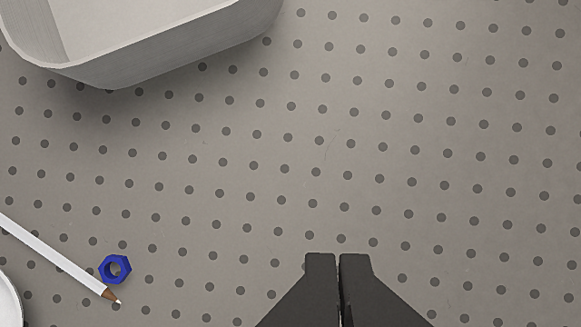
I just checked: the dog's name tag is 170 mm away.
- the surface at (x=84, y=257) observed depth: 379 mm
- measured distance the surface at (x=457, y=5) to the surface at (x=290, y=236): 206 mm
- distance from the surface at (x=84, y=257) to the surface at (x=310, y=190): 178 mm
